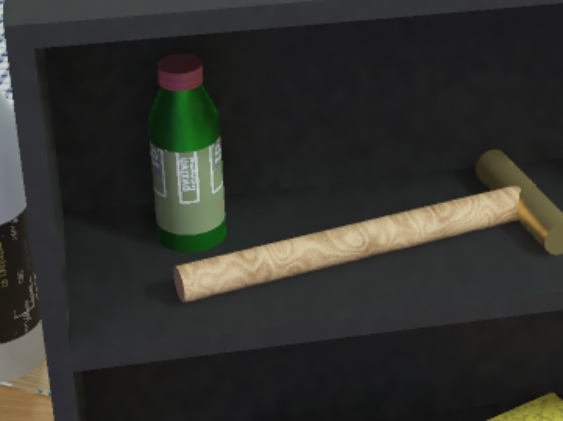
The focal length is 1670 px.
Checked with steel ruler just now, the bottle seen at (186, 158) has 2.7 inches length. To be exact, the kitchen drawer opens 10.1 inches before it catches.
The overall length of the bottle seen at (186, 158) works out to 2.7 inches.
